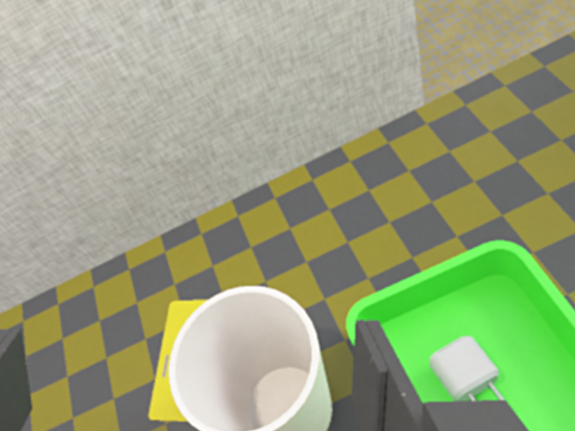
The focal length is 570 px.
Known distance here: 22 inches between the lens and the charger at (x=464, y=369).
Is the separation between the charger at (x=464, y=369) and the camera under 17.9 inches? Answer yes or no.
no
